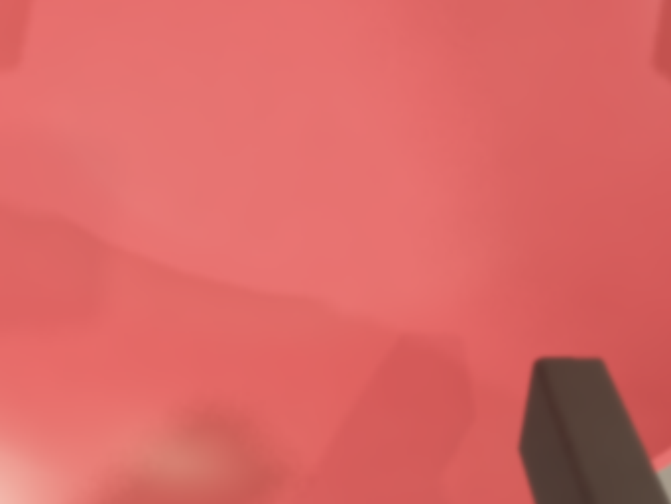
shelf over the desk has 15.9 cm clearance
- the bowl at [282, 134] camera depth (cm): 13.9
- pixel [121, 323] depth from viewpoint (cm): 15.4
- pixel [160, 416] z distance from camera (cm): 15.7
